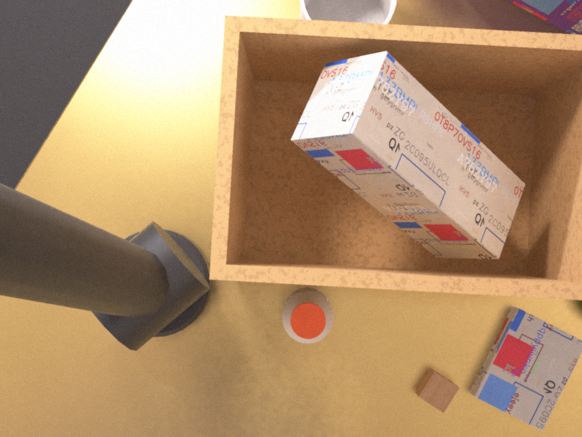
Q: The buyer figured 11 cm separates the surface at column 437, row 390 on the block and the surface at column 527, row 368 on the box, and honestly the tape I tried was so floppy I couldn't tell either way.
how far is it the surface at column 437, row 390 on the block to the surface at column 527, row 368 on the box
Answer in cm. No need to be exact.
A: 9 cm.
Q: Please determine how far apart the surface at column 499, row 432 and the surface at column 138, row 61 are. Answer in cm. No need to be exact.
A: 51 cm.
